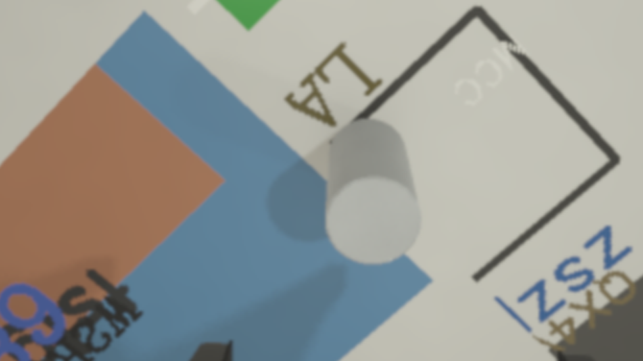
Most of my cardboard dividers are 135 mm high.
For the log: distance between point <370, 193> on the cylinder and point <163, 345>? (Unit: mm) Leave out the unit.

127

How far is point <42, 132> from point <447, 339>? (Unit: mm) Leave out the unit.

165

